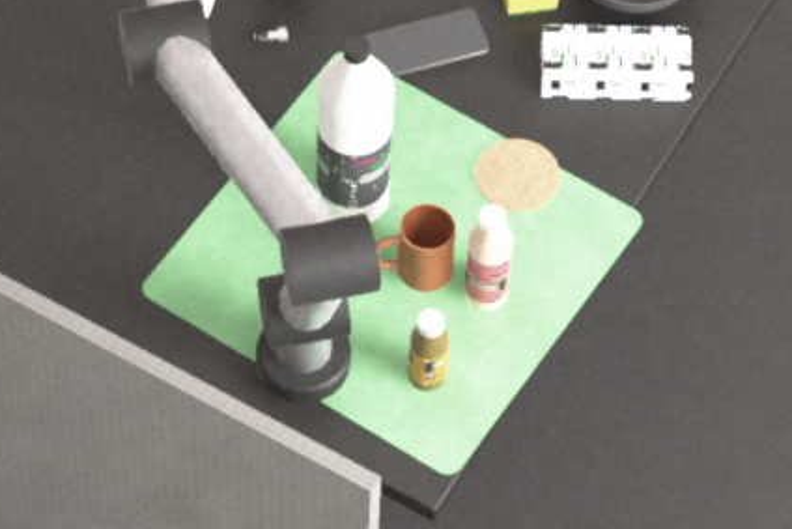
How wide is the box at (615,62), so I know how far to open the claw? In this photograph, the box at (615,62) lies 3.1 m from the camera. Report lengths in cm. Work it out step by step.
Distance from the camera = 310.0 cm (given)
Opposite edges: (616, 98), (617, 27)
Apparent size = sqrt((617 - 616)^2 + (98 - 27)^2) = 71 px
Focal length: about 3290 px
Actual size = distance from the camera * apparent size / focal length = 310.0 * 71 / 3290 = 6.7 cm
